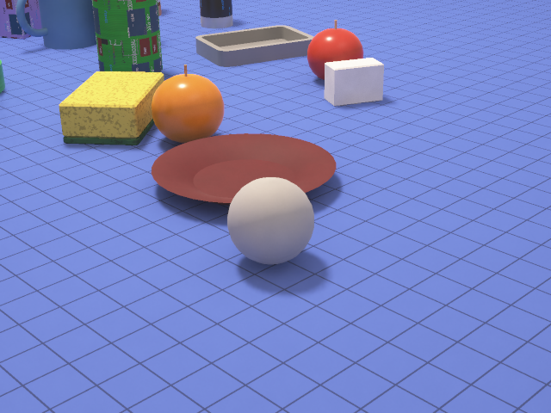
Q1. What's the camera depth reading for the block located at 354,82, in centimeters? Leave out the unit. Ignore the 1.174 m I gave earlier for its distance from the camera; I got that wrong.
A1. 84.4

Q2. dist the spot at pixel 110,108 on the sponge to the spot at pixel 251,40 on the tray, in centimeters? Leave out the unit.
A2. 38.3

